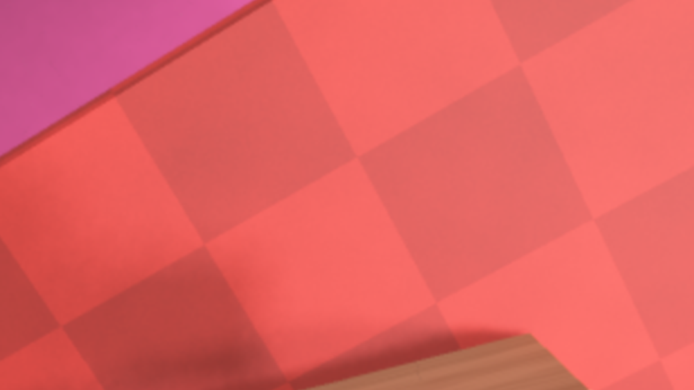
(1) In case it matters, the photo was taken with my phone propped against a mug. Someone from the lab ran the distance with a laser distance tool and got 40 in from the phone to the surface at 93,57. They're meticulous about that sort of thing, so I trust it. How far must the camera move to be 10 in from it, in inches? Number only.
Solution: 30
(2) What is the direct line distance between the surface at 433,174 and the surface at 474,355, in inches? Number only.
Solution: 1.8
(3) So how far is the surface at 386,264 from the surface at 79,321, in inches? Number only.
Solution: 3.1
